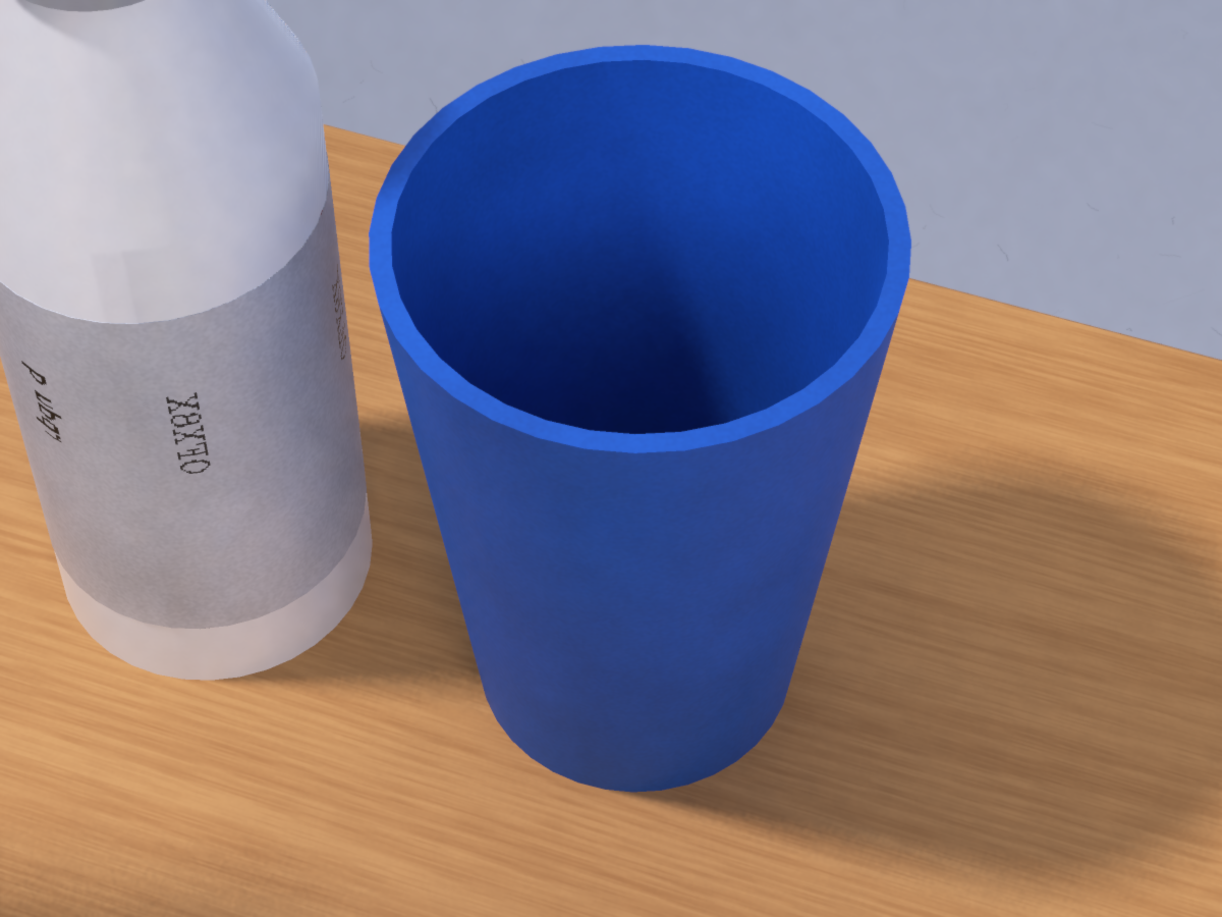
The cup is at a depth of 17 inches.
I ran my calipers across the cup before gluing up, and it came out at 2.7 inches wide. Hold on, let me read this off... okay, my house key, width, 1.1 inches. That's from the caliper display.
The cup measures 2.7 inches across.
